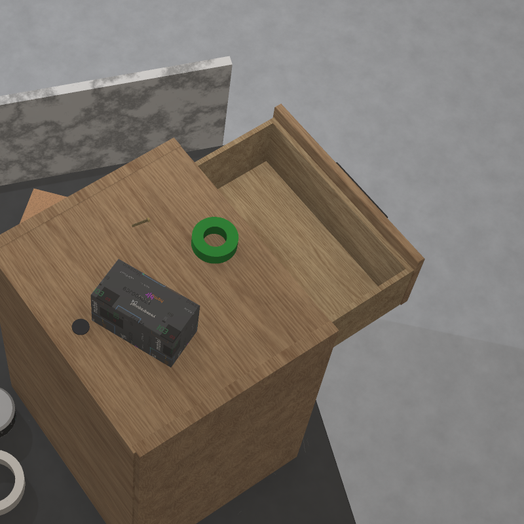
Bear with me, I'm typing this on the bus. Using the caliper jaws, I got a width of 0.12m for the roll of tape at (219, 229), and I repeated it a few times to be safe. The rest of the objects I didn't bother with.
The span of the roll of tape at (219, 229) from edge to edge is 0.12m.
